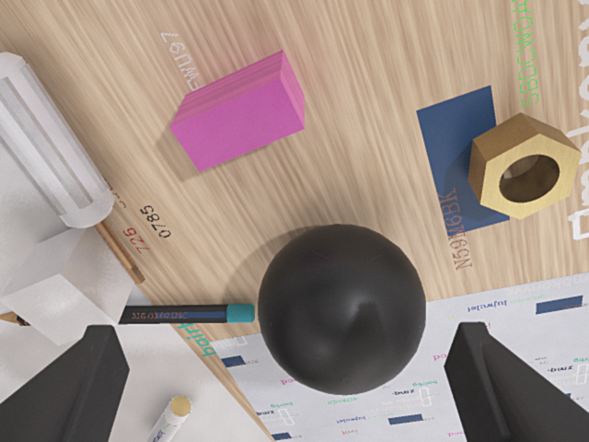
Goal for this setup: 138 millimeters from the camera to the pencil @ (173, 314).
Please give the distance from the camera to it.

228 millimeters.

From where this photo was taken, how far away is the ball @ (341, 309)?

152 millimeters.

